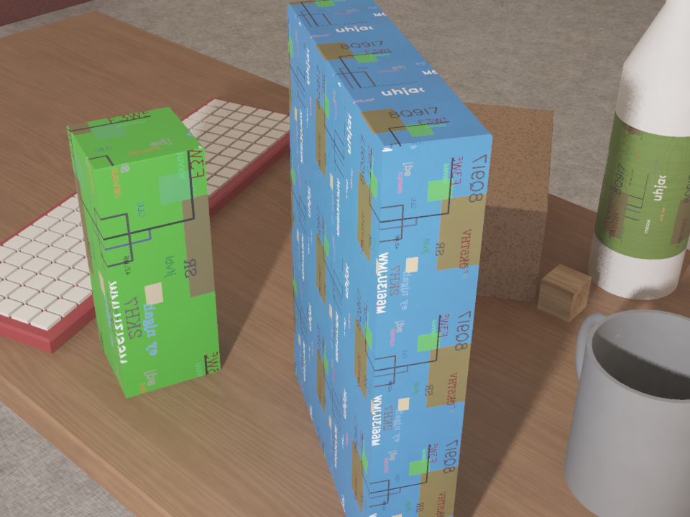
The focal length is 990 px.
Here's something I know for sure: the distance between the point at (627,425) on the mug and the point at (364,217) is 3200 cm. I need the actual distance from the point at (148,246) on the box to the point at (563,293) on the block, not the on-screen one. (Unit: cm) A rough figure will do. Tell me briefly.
About 33 cm apart.
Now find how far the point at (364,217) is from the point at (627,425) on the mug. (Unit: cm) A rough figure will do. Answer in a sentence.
About 22 cm, going by the photo. Is 3200 cm a typo?
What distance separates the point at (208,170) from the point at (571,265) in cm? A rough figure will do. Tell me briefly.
About 36 cm, straight-line.
